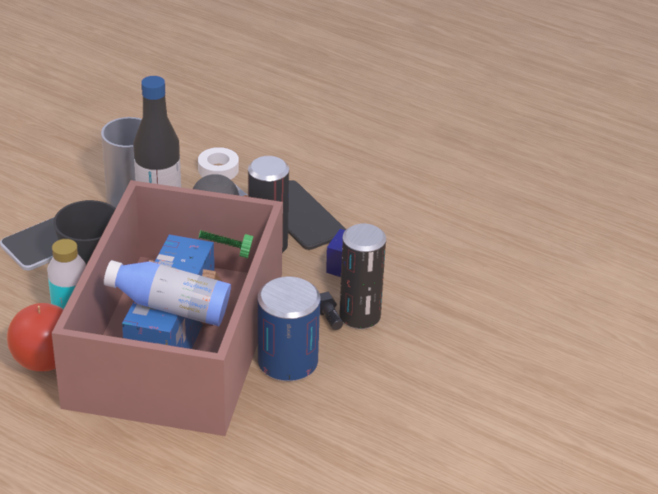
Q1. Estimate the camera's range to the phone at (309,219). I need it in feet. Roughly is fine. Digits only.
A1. 7

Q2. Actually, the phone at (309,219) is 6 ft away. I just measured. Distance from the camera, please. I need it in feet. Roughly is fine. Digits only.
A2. 6

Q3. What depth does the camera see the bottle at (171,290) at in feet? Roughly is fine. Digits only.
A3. 5

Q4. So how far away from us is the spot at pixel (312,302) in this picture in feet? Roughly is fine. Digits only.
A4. 5

